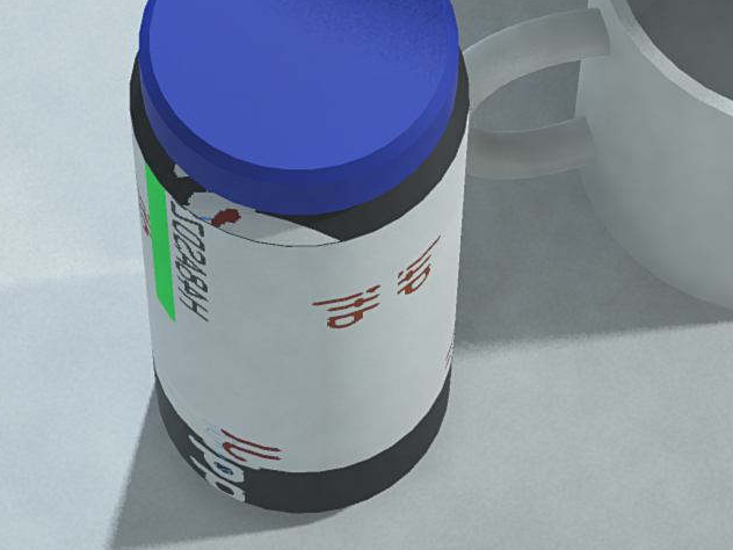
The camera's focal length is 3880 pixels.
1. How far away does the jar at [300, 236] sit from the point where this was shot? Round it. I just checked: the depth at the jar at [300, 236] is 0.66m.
0.66m
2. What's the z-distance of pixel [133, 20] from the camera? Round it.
0.82m
